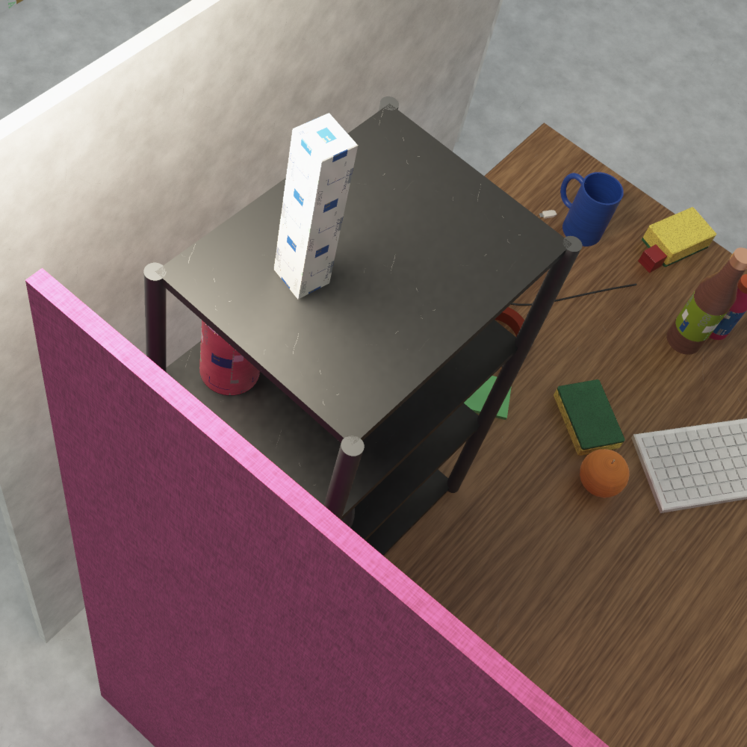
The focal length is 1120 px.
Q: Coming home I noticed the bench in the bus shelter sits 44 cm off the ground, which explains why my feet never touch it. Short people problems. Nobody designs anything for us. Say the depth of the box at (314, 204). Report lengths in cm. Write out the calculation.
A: Actual span ≈ 5.5 cm
Opposite edges: (283, 202), (344, 210)
Apparent span = √((344 - 283)² + (210 - 202)²) = 62 px
Distance = focal length × actual span / apparent span = 1120 × 5.5 / 62 = 99.4 cm
